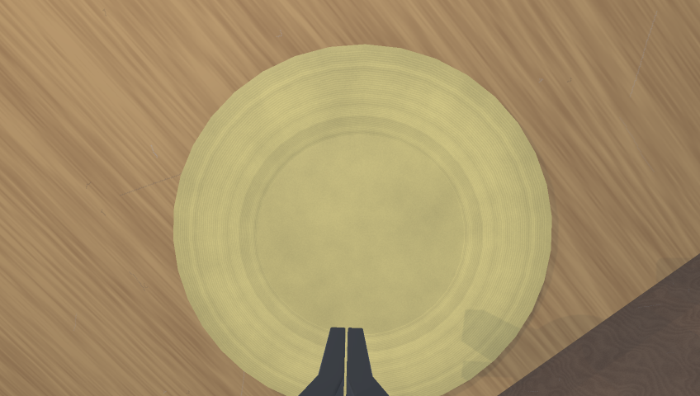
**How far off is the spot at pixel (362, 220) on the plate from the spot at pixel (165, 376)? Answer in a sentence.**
The 3D distance between the spot at pixel (362, 220) on the plate and the spot at pixel (165, 376) comes to 198mm.

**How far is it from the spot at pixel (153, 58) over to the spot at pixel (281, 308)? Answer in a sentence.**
Measured in 3D, the distance from the spot at pixel (153, 58) to the spot at pixel (281, 308) is 192mm.

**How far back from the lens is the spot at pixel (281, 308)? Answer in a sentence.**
The z-distance from the camera to the spot at pixel (281, 308) is 237mm.

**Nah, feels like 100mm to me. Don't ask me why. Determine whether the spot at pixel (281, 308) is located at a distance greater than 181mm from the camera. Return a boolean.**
True

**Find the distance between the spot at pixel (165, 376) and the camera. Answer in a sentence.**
The range from the camera to the spot at pixel (165, 376) is 254mm.

